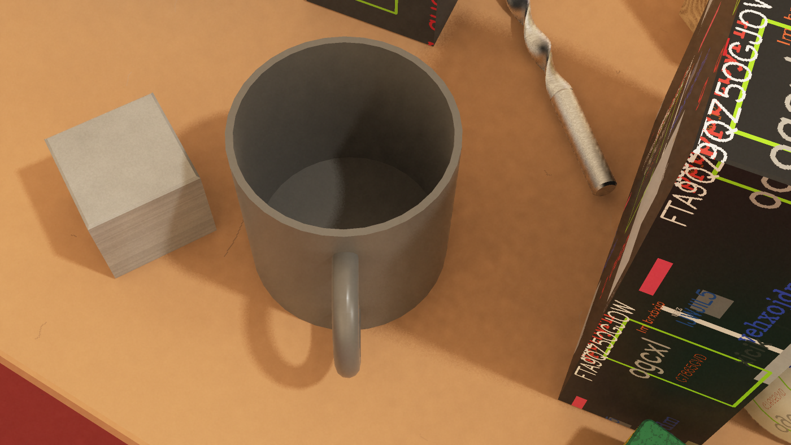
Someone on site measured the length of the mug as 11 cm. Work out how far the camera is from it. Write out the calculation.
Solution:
Real size = 11.0 cm (given)
Edges: (318, 39), (391, 320)
Size in the image = sqrt((391 - 318)**2 + (320 - 39)**2) = 290 px
Focal length ~ 980 px
Distance from the camera = focal length * real size / size in the image = 980 * 11.0 / 290 = 37.2 cm
